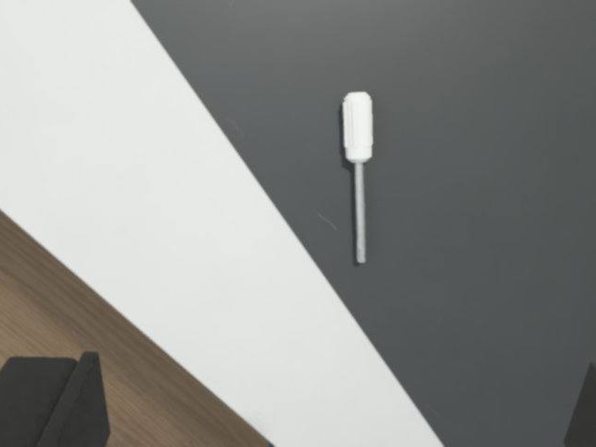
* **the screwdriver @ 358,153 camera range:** 34.2cm
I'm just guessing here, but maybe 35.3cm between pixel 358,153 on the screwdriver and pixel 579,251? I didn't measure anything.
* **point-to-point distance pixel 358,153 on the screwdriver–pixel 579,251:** 17.7cm
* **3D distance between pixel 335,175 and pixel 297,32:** 9.2cm
